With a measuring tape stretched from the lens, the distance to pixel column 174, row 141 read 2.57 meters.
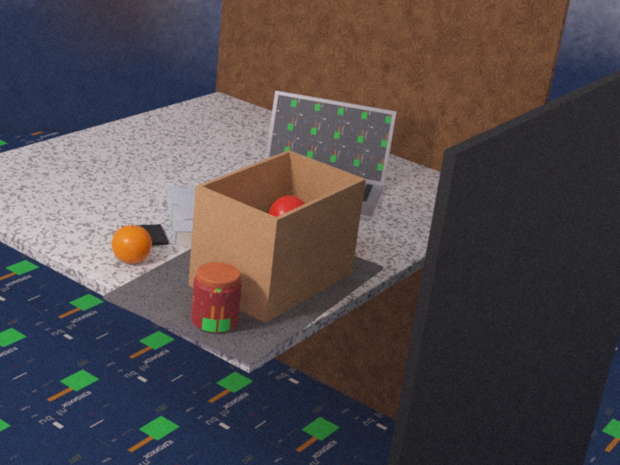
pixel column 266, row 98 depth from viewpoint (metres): 2.85
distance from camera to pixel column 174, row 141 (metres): 2.57
